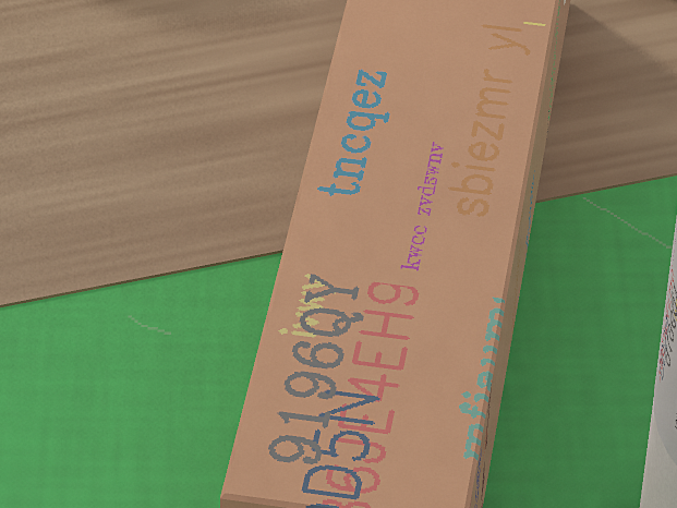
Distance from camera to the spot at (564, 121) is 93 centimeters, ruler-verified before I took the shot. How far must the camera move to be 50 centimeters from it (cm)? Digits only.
43
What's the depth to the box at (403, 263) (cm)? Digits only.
81.1
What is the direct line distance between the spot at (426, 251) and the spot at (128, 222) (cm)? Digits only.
11.7
